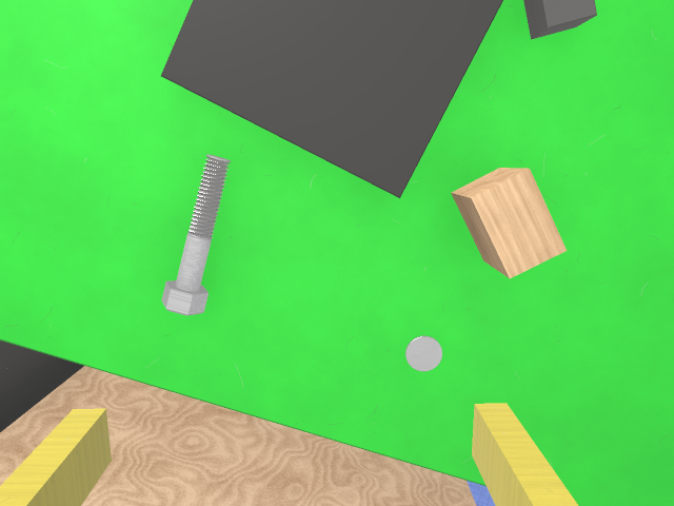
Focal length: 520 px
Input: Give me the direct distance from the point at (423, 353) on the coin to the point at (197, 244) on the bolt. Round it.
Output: approx 17 cm
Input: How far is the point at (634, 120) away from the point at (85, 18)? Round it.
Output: Estimated: 35 cm.
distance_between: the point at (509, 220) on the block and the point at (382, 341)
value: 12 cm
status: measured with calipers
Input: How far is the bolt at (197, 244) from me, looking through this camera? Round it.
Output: Depth: 32 cm.
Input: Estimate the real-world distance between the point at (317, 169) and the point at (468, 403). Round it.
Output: It comes to 19 cm.
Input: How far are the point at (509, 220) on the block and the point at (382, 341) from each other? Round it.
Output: That's given as 12 cm.
